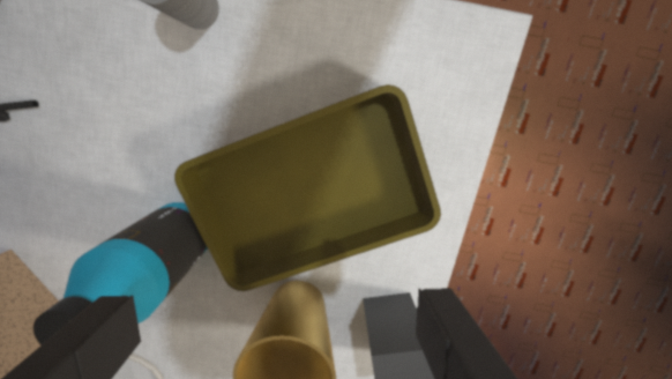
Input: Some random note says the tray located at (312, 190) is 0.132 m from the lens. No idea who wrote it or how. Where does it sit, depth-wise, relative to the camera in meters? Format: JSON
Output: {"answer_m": 0.293}
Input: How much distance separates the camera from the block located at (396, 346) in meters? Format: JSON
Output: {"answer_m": 0.26}
